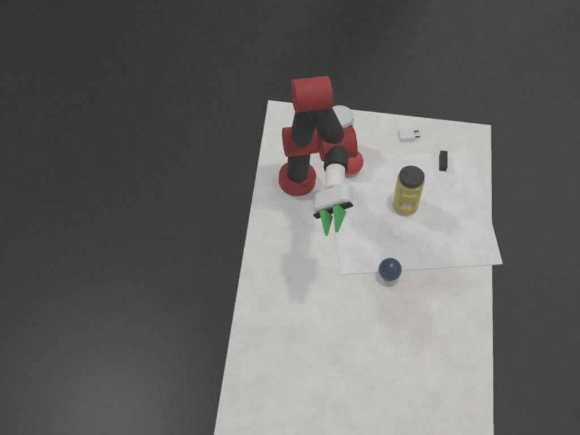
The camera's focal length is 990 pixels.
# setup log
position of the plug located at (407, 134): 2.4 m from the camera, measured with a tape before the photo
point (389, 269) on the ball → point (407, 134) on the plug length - 0.41 m.
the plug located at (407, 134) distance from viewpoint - 2.4 m.
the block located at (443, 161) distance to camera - 2.35 m.
